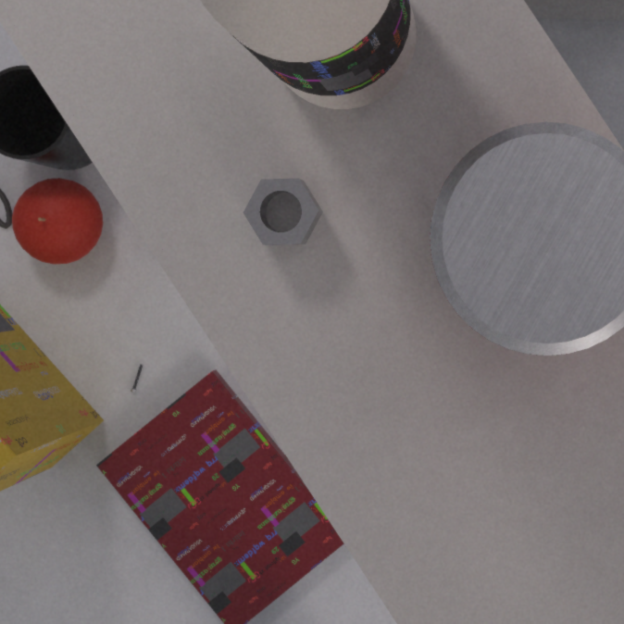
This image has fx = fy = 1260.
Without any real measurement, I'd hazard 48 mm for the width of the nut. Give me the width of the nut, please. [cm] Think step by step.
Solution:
Distance ≈ 49.0 cm
Opposite edges: (243, 213), (321, 210)
Size in the image = √((321 - 243)² + (213 - 210)²) = 78 px
Actual size = distance · size in the image / focal length = 49.0 · 78 / 1260 = 3.0 cm
